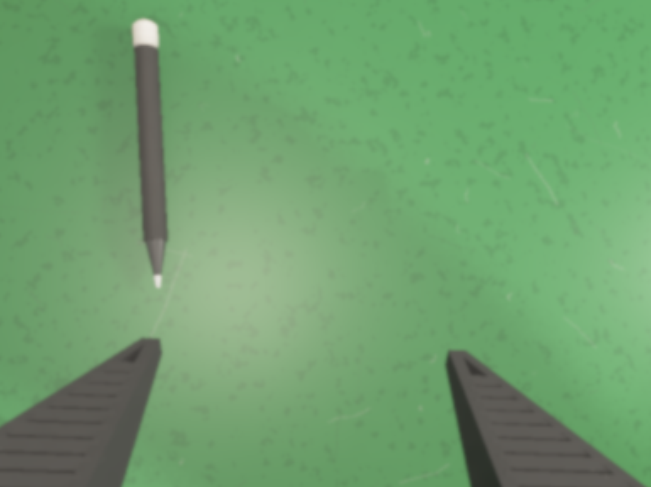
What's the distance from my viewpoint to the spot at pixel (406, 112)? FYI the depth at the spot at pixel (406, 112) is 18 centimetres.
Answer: 18 centimetres.
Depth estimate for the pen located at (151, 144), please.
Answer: About 15.9 centimetres.
